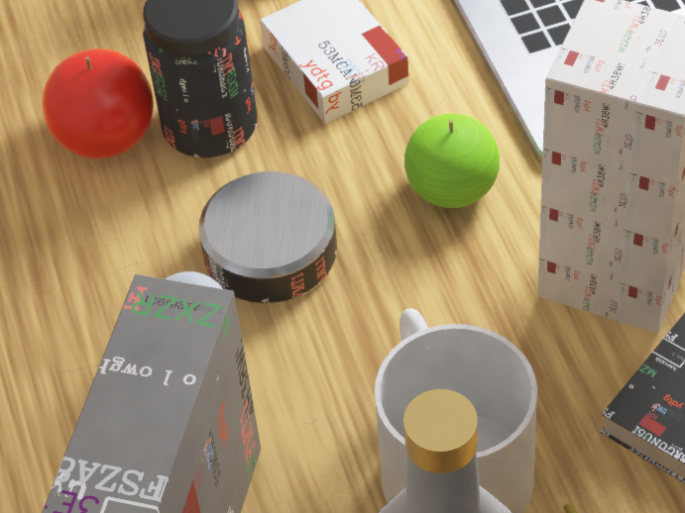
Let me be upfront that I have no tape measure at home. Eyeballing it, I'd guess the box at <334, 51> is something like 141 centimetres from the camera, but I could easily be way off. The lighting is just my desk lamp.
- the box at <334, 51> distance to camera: 129 centimetres
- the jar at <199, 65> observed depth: 120 centimetres
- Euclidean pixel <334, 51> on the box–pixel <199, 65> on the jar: 12 centimetres
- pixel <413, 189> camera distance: 125 centimetres
